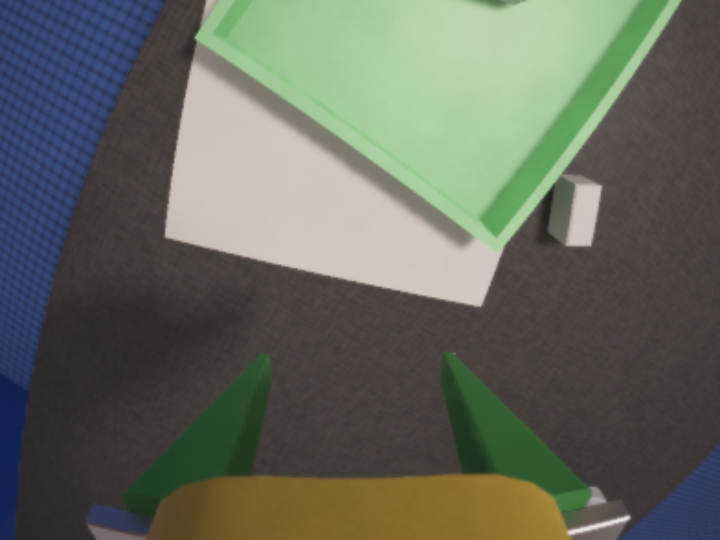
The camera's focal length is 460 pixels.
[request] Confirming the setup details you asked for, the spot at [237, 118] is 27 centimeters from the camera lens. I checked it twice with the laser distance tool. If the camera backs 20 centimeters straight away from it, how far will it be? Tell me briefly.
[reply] Going by the figure you gave, it's 47 centimeters.
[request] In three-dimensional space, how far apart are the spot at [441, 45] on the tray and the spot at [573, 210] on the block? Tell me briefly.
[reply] Straight line: 13.6 centimeters.
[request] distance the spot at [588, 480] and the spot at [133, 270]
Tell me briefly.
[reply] Straight line: 50.9 centimeters.
